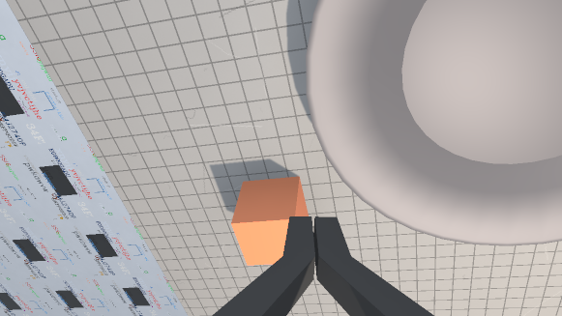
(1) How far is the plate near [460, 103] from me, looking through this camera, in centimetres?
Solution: I'd say 20.9 centimeters.
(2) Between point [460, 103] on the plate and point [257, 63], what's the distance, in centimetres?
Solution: approx 10.7 centimeters
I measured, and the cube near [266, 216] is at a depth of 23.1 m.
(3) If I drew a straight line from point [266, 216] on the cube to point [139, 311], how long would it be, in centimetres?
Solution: approx 159 centimeters
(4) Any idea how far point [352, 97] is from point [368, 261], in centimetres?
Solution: 14.4 centimeters
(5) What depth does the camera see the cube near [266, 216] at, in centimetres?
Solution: It looks closer to 23.1 centimeters, so I'd double-check that 23.1 m.
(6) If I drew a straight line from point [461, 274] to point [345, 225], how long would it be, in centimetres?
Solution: Straight line: 9.6 centimeters.
